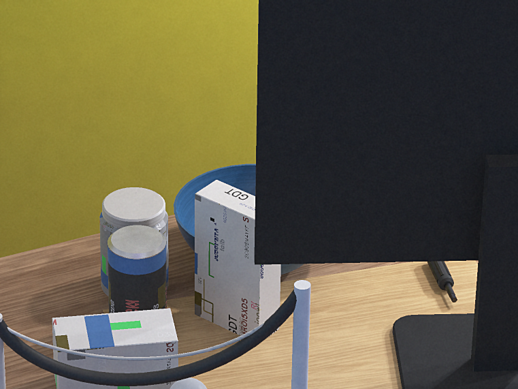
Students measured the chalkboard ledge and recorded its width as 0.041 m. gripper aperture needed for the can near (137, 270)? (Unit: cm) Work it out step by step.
Depth ~ 292.1 cm
Opposite edges: (108, 269), (165, 268)
Apparent size = sqrt((165 - 108)**2 + (269 - 268)**2) = 57 px
Focal length ~ 2600 px
True size = depth * apparent size / focal length = 292.1 * 57 / 2600 = 6.4 cm
